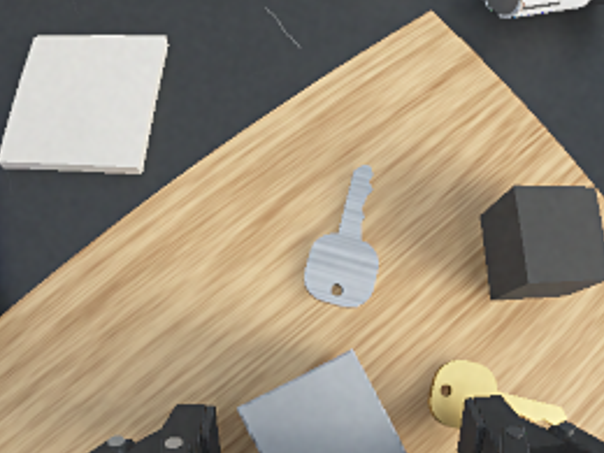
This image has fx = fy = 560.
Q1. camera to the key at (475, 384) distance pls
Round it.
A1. 0.17 m.

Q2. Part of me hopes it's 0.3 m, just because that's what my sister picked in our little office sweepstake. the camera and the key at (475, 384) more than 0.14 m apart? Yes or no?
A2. Yes.

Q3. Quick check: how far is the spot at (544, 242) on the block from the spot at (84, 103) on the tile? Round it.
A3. 0.16 m.

